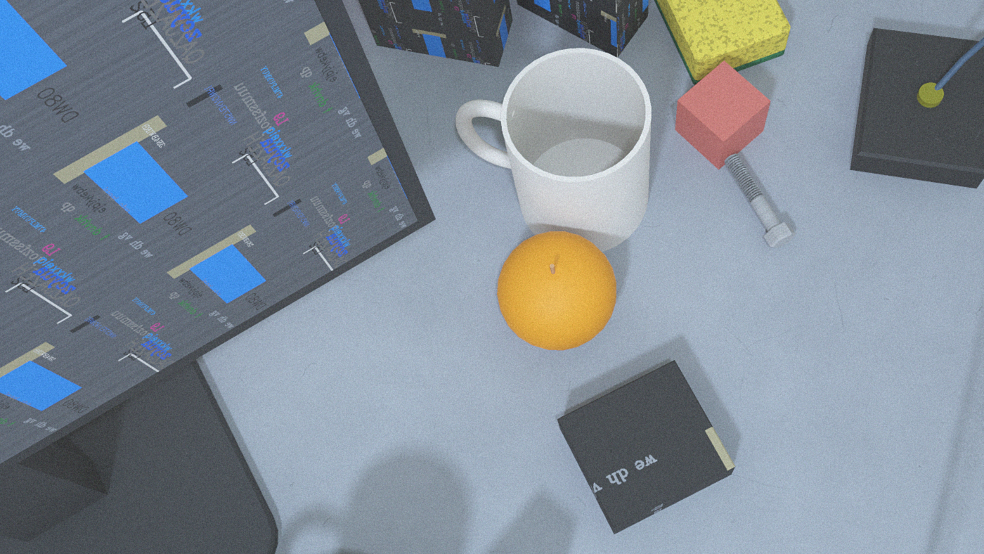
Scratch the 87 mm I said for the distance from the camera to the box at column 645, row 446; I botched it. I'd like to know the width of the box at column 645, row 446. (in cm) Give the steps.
Depth ~ 62.8 cm
Endpoints: (584, 477), (706, 415)
Size in pixels = sqrt((706 - 584)**2 + (477 - 415)**2) = 137 px
Focal length ~ 1100 px
Actual size = depth * size in pixels / focal length = 62.8 * 137 / 1100 = 7.8 cm
